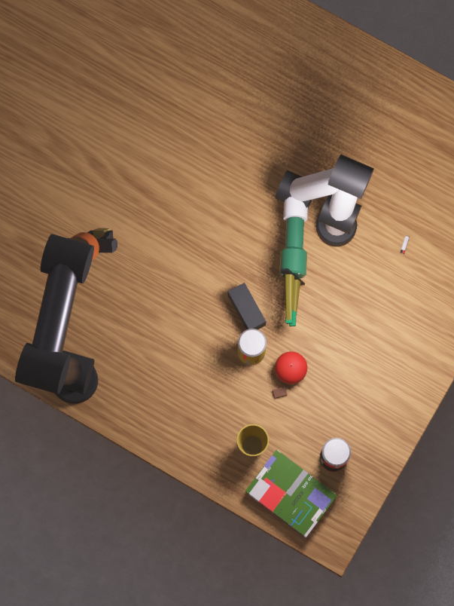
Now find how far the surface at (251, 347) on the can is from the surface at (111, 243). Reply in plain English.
Close to 0.47 m.
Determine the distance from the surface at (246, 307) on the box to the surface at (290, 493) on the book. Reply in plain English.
They're about 0.45 m apart.
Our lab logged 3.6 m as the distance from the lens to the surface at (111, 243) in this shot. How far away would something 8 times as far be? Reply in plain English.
Going by the figure you gave, it's 28.8 m.
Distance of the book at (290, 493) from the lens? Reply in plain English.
3.87 m.
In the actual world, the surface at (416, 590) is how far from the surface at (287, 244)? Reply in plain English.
1.1 m
